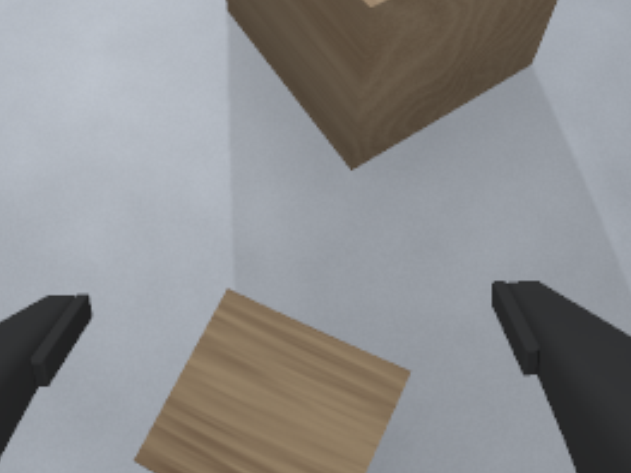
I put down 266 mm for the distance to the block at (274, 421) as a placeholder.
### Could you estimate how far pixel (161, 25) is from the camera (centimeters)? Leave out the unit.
19.9

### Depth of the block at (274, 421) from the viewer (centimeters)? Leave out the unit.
12.7

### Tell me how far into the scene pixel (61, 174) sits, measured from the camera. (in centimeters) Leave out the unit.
18

